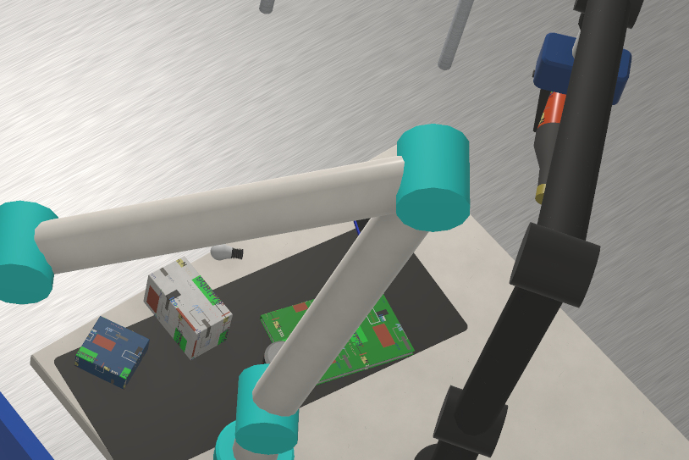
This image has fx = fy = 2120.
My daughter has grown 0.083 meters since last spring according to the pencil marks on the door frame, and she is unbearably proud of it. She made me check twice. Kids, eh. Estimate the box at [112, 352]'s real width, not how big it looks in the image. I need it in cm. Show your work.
Distance from the camera ≈ 300.3 cm
Edges: (85, 339), (138, 365)
Apparent span = √((138 - 85)² + (365 - 339)²) = 59 px
True span = distance from the camera × apparent span / focal length = 300.3 × 59 / 2120 = 8.4 cm
